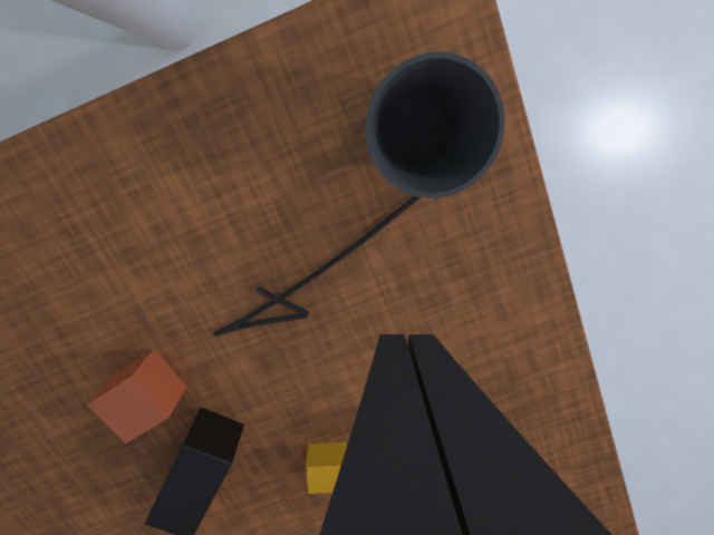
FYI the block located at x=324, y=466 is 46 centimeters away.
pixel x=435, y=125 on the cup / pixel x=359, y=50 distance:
8.7 centimeters
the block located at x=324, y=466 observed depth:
46 centimeters
